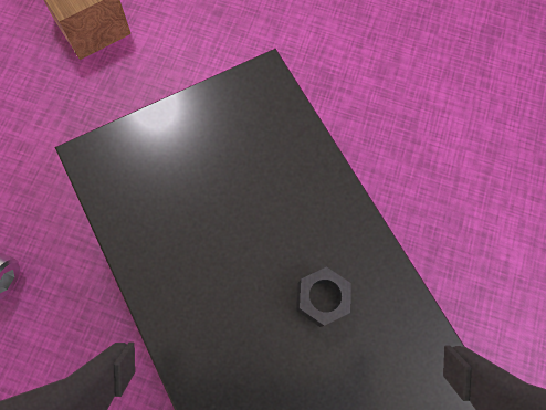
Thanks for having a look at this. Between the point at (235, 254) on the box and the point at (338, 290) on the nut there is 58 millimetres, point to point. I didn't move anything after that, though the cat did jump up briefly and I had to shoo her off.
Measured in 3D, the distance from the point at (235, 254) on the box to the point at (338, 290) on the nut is 58 millimetres.
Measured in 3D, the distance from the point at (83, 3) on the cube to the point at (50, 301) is 225 millimetres.
